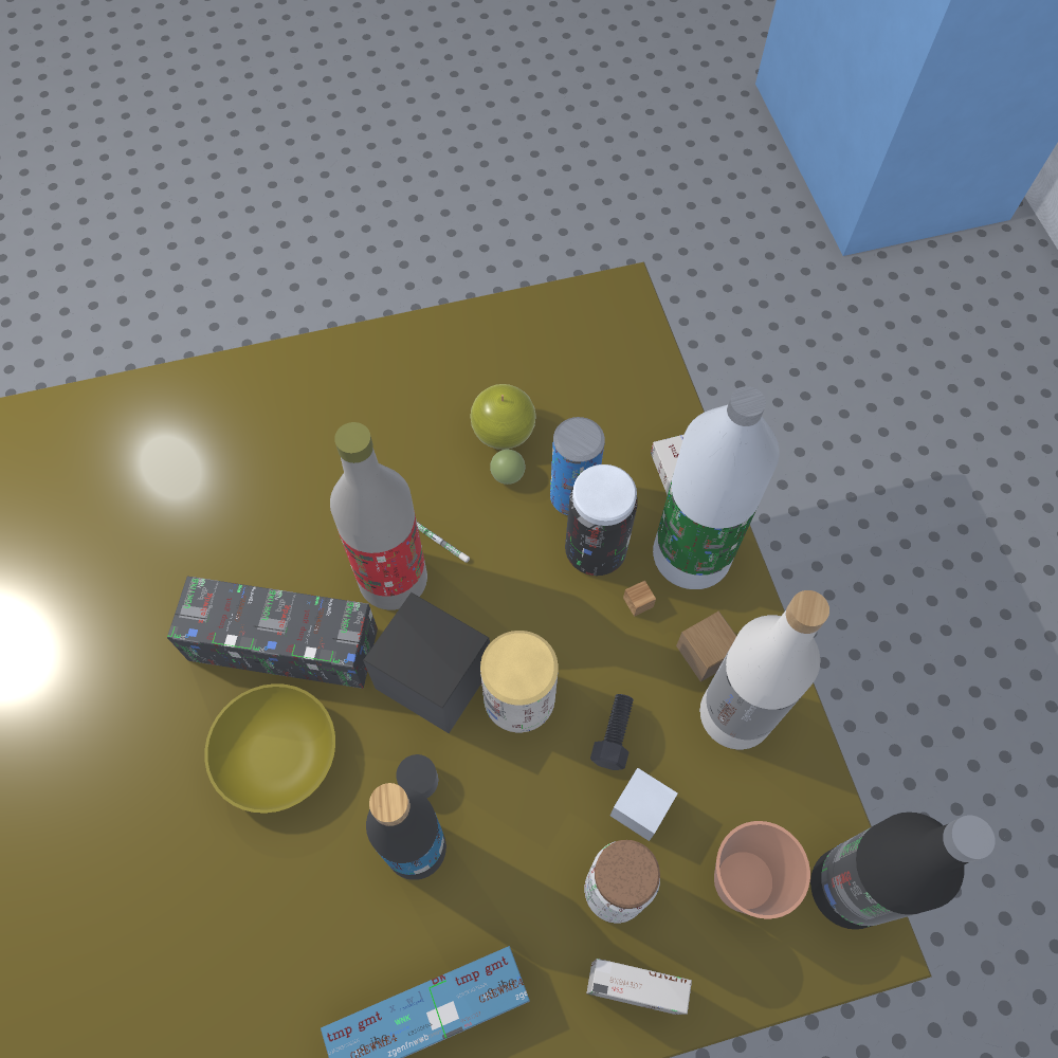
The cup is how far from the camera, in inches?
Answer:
39.3 inches.
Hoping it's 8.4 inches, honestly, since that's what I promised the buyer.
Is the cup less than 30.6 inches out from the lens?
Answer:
Nope.
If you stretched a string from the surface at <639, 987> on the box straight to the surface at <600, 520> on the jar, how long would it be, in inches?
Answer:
16.7 inches.
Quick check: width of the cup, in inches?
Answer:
3.5 inches.
